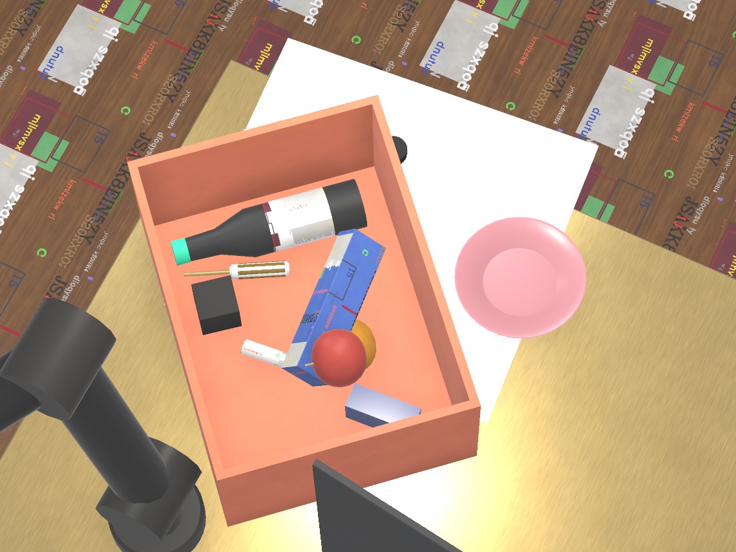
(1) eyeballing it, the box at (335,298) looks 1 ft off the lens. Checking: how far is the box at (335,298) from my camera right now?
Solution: Roughly 9.2 ft from the viewpoint.
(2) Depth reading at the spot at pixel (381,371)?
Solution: The spot at pixel (381,371) sits about 9.5 ft away.
